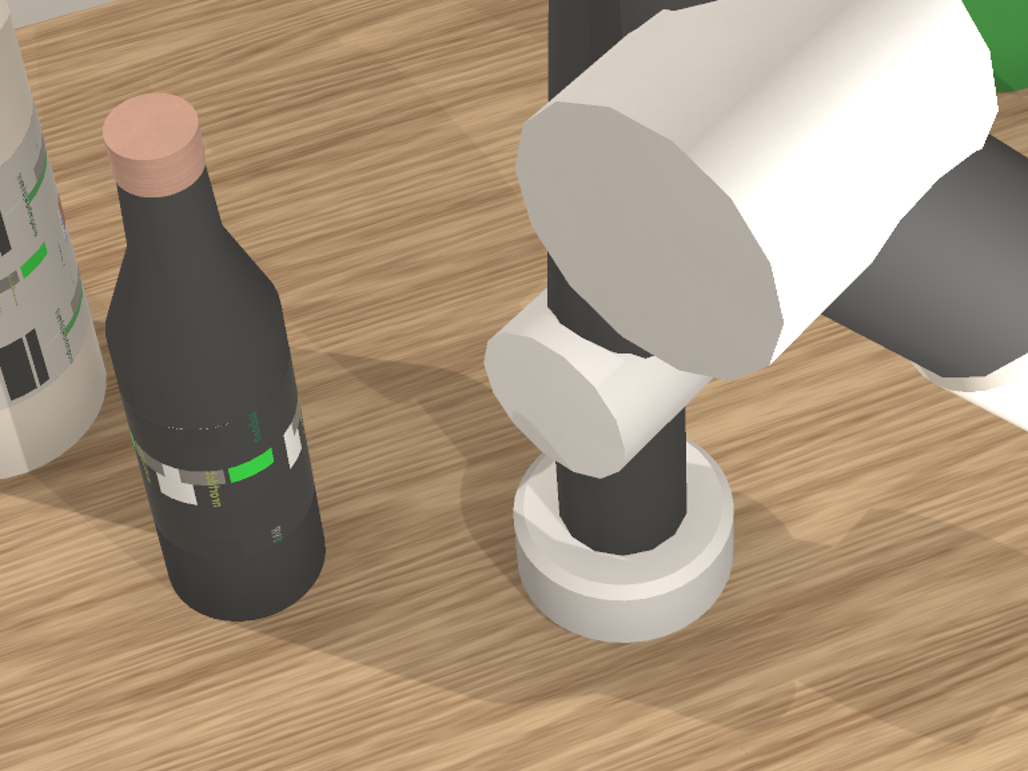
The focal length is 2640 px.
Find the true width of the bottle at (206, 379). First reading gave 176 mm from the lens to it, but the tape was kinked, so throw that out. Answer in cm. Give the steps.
Depth ≈ 89.6 cm
Endpoints: (115, 373), (287, 340)
Size in the image = √((287 - 115)² + (373 - 340)²) = 175 px
Real size = depth · size in the image / focal length = 89.6 · 175 / 2640 = 5.9 cm
